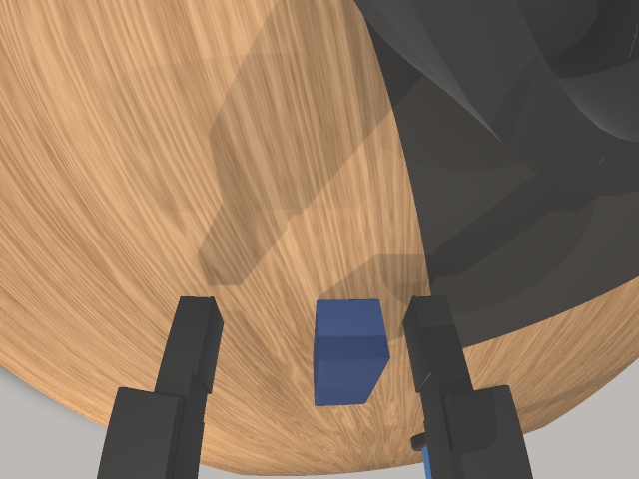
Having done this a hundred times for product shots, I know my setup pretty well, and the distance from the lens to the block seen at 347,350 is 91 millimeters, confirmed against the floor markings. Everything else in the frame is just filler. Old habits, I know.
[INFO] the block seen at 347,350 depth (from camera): 91 millimeters
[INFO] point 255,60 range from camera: 54 millimeters
